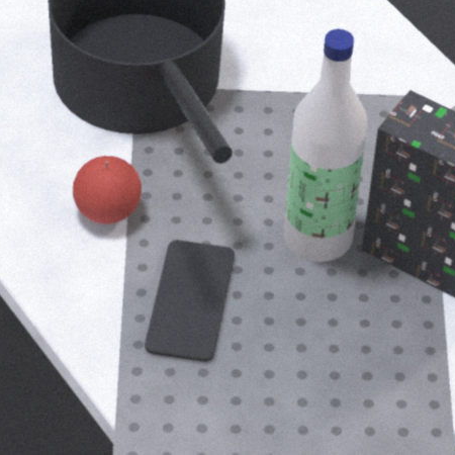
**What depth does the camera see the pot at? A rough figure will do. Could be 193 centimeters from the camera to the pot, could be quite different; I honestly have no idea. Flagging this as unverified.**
about 242 centimeters

